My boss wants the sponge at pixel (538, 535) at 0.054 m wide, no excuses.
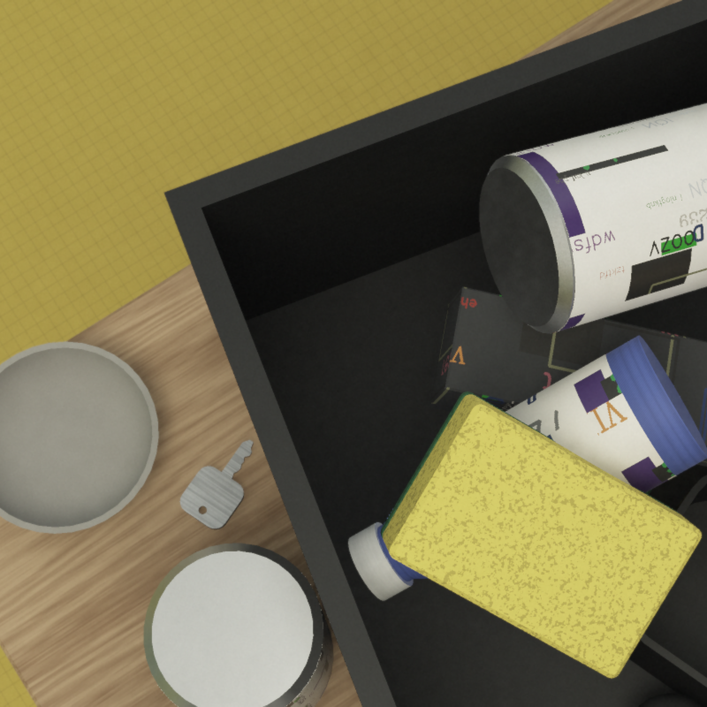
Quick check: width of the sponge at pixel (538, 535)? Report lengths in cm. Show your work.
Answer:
Distance from the camera ≈ 66.2 cm
Opposite edges: (494, 614), (584, 459)
Span in the image = √((584 - 494)² + (614 - 459)²) = 179 px
Focal length ≈ 1750 px
Real span = distance from the camera · span in the image / focal length = 66.2 · 179 / 1750 = 6.8 cm
